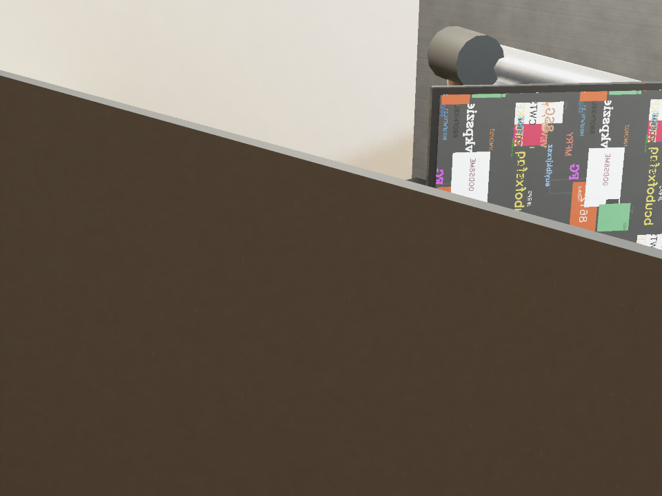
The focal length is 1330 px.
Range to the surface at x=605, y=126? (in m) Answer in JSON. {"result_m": 1.54}
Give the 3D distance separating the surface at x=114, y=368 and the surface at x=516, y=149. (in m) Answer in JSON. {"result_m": 0.56}
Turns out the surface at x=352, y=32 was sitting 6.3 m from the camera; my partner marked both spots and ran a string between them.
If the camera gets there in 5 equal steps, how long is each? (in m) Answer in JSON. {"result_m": 1.26}
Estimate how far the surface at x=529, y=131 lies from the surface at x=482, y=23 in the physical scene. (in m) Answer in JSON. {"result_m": 1.19}
